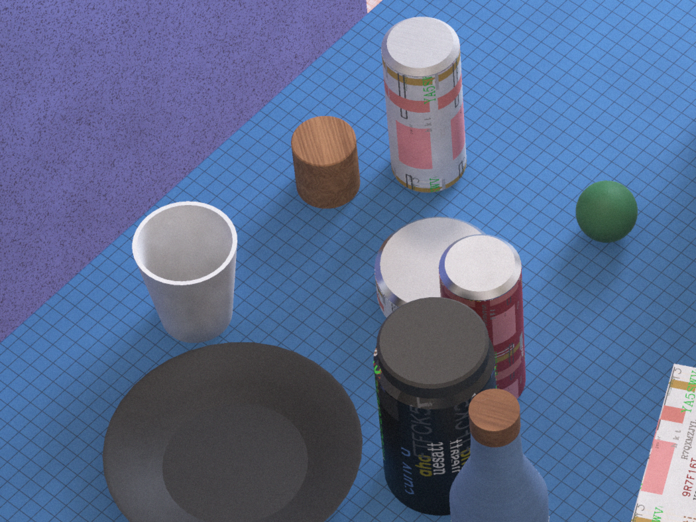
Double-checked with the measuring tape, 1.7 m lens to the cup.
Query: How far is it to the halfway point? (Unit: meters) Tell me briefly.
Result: It works out to 0.85 metres.
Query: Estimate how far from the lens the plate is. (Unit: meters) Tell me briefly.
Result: The range from the camera to the plate is 1.65 metres.
